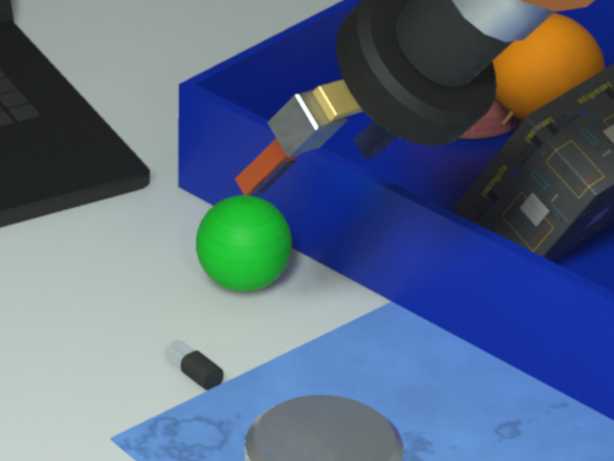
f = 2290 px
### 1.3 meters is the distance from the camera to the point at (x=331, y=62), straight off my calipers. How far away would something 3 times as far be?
3.9 meters

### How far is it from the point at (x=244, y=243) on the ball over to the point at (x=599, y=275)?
0.189 meters

